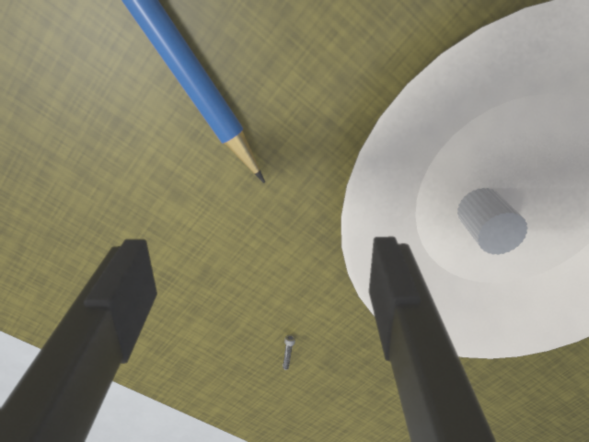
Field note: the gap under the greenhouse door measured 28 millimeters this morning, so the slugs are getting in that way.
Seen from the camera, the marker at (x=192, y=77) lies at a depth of 171 millimeters.
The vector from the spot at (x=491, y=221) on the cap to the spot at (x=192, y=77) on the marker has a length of 140 millimeters.
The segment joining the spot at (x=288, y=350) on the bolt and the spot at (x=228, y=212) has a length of 96 millimeters.
